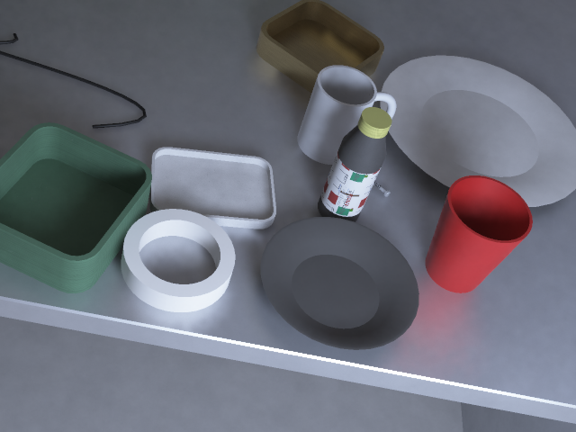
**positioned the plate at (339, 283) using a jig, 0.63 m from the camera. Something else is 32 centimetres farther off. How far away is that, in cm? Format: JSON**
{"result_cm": 95}

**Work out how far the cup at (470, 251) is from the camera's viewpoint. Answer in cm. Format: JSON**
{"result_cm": 61.1}

